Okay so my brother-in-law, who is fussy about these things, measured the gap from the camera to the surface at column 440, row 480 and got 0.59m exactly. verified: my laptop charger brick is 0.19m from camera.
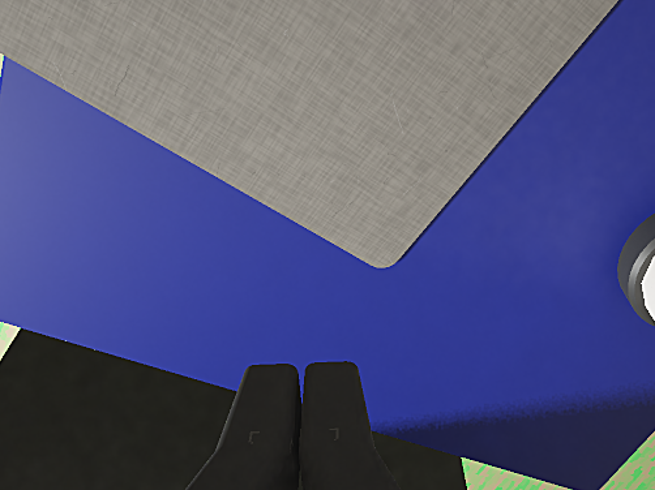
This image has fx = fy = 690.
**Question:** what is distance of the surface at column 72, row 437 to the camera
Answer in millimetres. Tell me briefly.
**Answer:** That's 487 mm.

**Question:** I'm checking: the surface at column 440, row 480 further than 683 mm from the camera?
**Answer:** No

